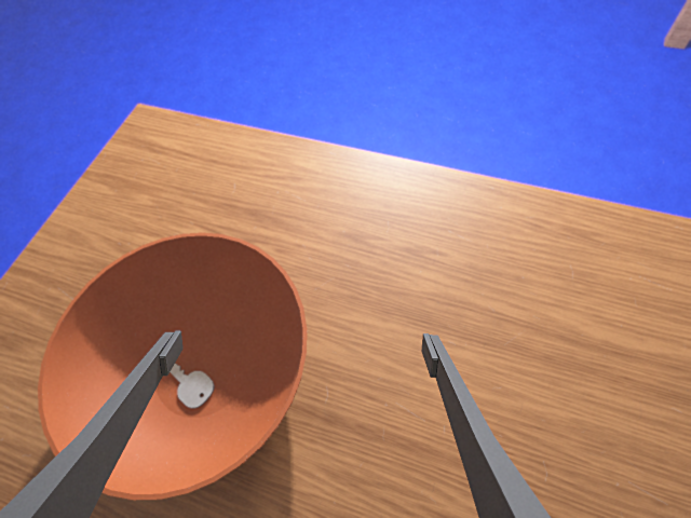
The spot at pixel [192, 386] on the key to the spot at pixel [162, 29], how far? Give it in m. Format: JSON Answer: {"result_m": 2.144}
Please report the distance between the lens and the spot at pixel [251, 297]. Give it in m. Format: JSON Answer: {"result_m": 0.385}
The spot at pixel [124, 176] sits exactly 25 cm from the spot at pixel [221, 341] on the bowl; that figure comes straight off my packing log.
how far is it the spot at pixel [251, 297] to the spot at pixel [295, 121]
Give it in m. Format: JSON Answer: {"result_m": 1.487}
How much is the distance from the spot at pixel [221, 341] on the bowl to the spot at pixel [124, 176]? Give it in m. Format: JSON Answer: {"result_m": 0.25}
